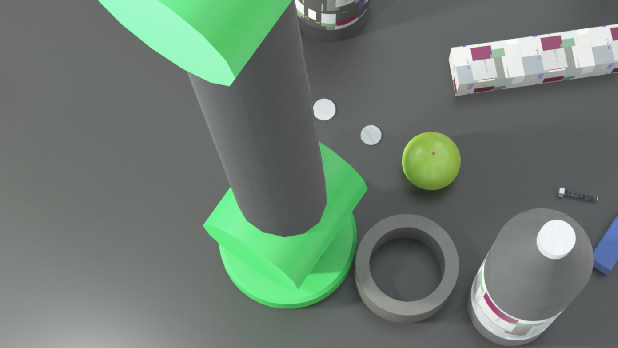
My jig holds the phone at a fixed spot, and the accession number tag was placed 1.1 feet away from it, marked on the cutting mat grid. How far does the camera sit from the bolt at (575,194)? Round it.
About 5 feet

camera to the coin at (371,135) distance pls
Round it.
About 5 feet

